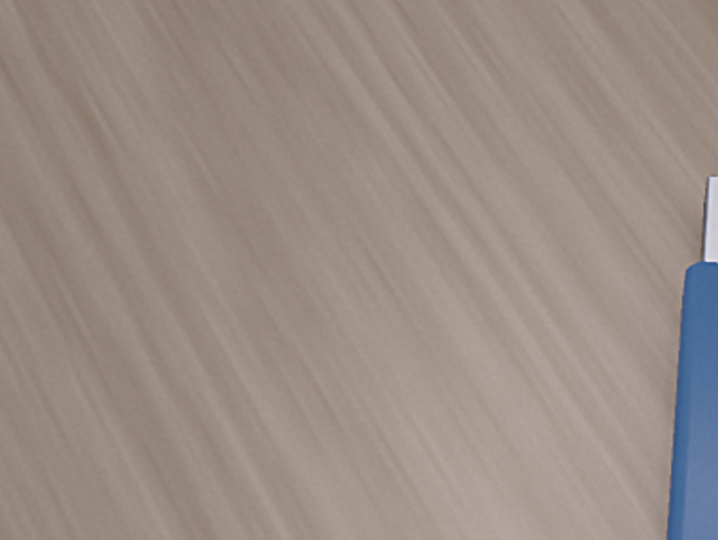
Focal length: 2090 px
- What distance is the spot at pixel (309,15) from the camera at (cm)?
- about 24.1 cm
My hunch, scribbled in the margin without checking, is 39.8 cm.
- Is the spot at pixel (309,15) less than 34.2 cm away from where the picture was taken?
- yes
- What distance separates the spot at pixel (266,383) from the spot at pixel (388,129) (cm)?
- about 3.5 cm
